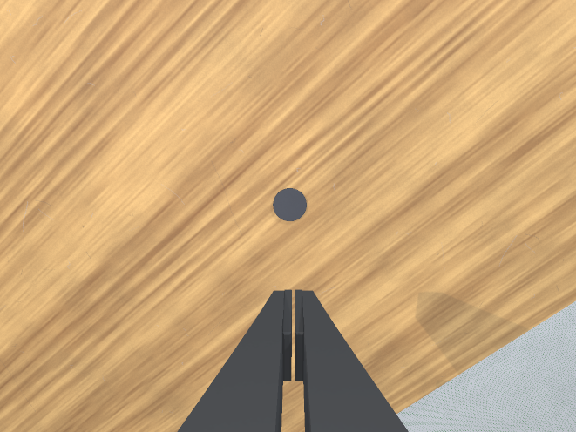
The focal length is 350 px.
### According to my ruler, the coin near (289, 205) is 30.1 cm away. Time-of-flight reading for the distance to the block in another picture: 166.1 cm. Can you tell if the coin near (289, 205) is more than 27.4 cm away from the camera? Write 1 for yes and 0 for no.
1

